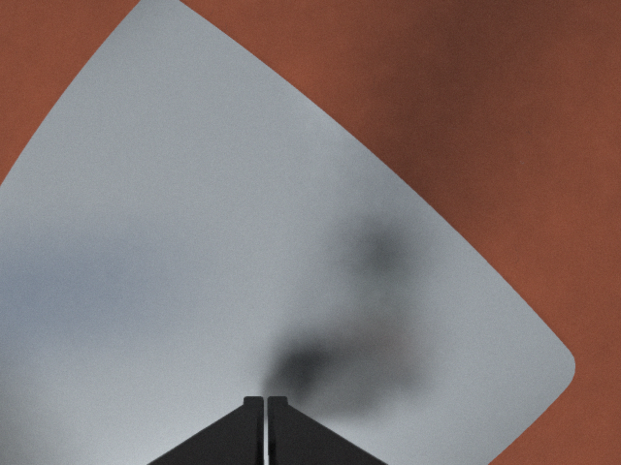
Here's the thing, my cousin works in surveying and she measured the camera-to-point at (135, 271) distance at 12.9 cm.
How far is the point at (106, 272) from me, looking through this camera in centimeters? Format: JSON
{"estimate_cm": 13.1}
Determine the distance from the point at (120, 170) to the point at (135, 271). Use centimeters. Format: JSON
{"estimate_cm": 3.4}
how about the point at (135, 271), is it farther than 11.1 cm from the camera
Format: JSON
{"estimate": true}
